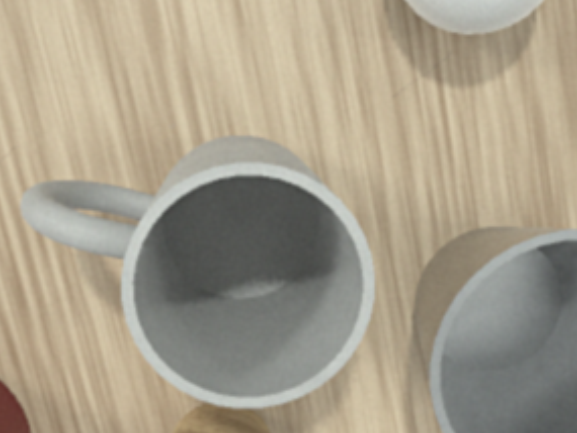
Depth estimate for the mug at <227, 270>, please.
about 0.304 meters
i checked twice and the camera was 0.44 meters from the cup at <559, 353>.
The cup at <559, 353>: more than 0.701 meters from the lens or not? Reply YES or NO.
NO
